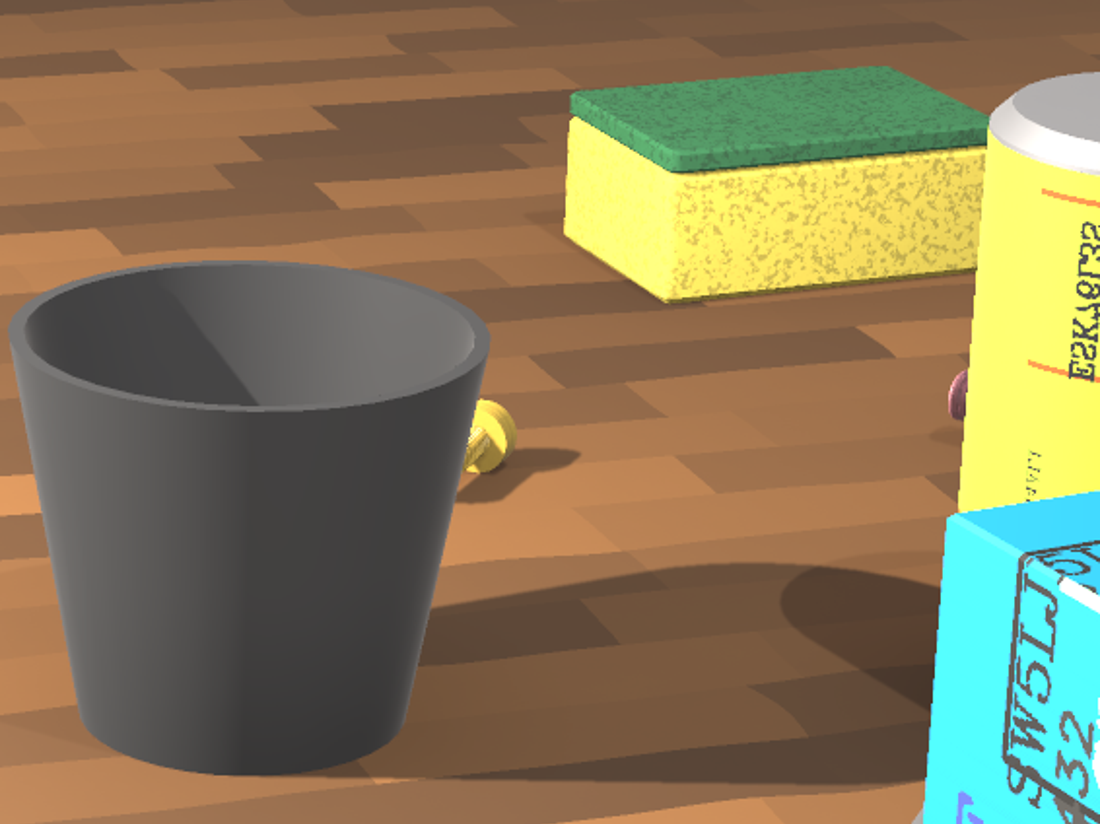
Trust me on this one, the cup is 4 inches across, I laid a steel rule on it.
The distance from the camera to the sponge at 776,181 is 56.7 inches.
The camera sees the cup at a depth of 40.7 inches.
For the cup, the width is 4 inches.
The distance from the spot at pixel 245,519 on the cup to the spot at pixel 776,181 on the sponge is 17.9 inches.
